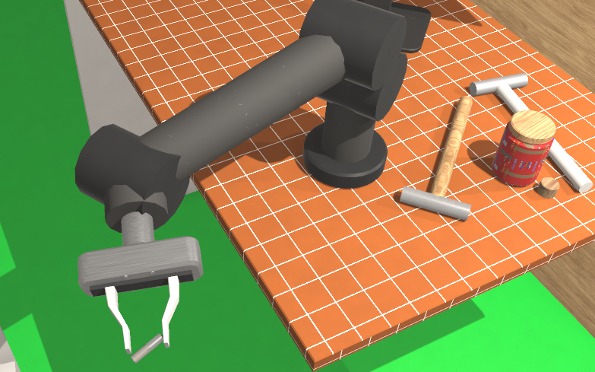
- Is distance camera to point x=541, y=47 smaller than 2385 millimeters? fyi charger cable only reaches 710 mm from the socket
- Yep.
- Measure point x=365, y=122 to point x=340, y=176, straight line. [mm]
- 103 millimeters.
